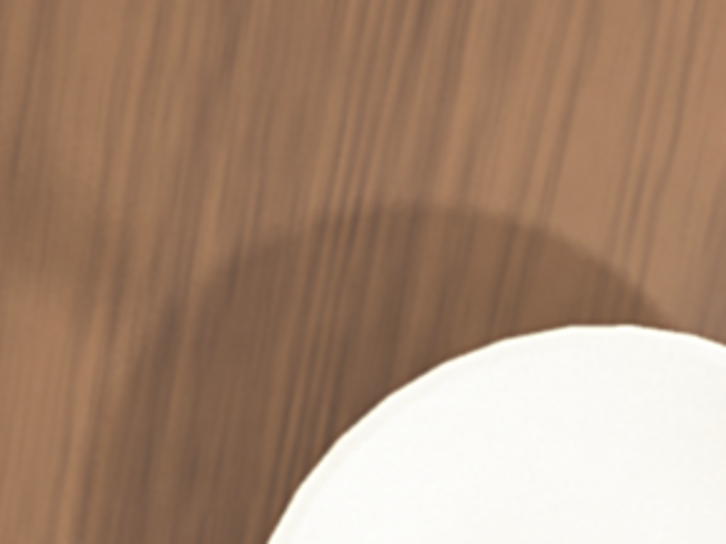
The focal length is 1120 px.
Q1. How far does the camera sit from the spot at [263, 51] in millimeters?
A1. About 205 mm

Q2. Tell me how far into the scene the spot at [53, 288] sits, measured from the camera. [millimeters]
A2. About 206 mm

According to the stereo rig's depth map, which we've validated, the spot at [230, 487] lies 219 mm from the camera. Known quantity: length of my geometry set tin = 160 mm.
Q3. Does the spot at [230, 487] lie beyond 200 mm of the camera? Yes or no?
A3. Yes

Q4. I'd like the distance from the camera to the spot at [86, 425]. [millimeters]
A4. About 217 mm

